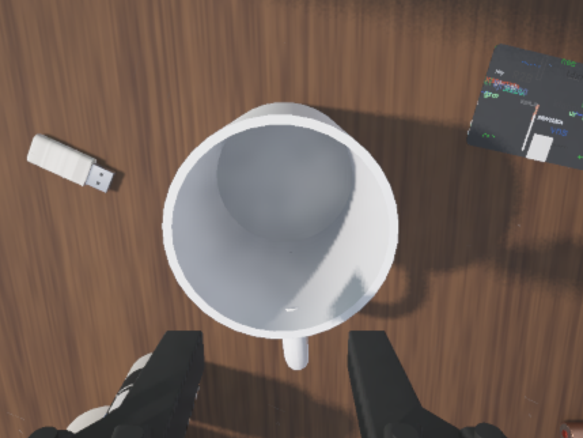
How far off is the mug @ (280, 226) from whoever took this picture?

26cm

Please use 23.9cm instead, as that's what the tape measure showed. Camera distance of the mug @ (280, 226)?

23.9cm

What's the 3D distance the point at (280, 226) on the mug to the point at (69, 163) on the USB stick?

10.8cm

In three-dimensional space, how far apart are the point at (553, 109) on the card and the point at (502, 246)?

7.5cm

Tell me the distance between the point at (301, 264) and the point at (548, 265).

14.5cm

